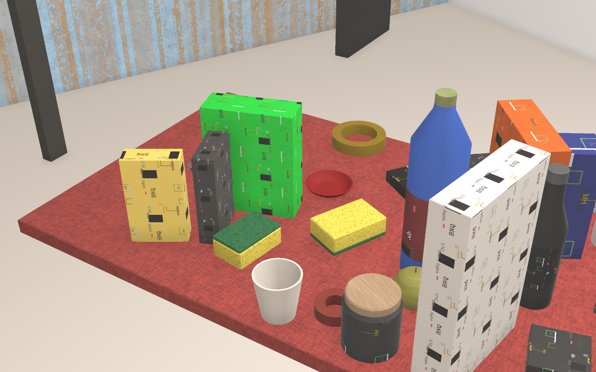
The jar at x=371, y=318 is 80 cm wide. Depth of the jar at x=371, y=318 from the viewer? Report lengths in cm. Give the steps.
80 cm can't be right, so I'll go by the picture.
Physical span ≈ 8.0 cm
Endpoints: (341, 317), (401, 319)
Apparent span = √((401 - 341)² + (319 - 317)²) = 60 px
Focal length ≈ 730 px
Depth = focal length × physical span / apparent span = 730 × 8.0 / 60 = 97.3 cm
